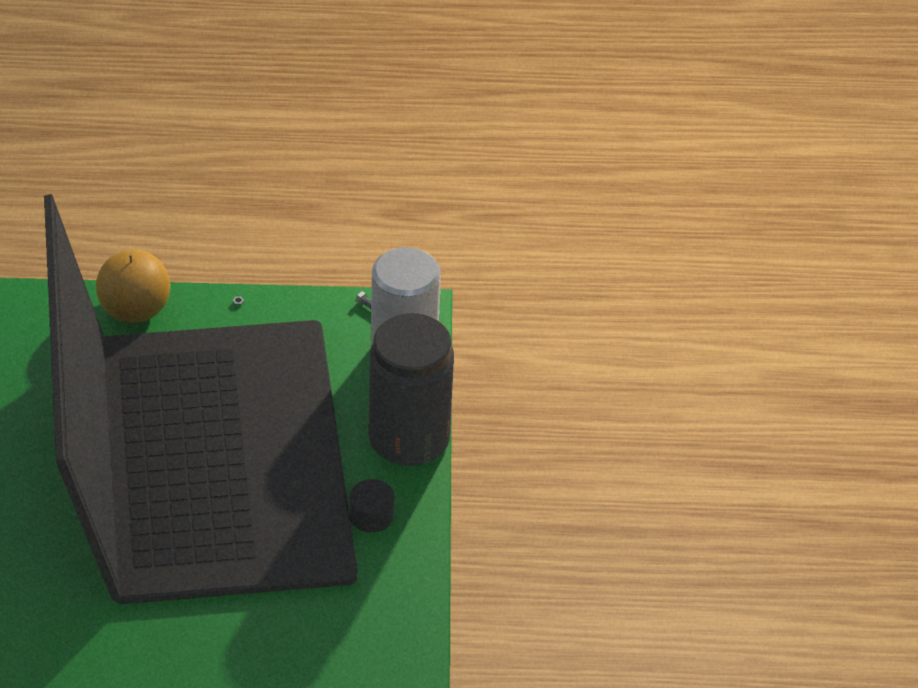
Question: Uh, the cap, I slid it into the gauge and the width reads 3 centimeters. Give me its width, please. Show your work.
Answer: True span = 3.0 cm (as stated)
So the width is 3.0 cm.
